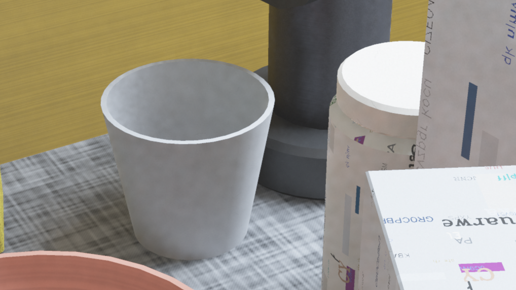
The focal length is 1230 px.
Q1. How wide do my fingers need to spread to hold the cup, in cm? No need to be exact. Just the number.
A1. 8

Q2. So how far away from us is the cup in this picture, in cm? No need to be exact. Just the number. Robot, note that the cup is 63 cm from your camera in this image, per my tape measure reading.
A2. 63

